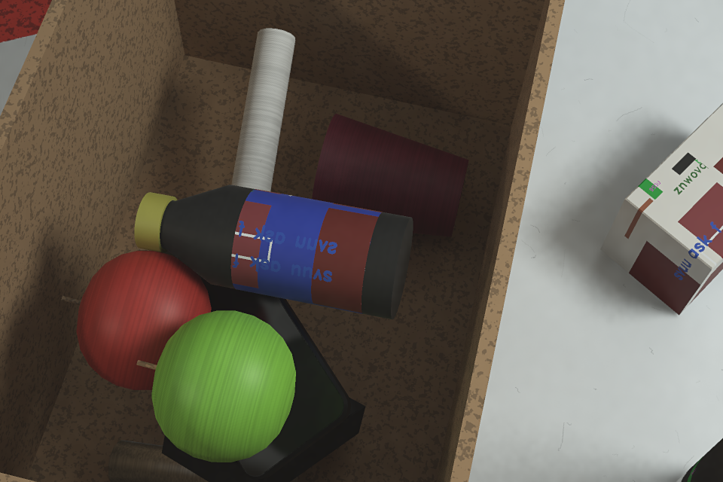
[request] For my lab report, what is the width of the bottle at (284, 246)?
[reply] 5.1 centimetres.
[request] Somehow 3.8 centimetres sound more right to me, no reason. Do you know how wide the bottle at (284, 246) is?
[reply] 5.1 centimetres.
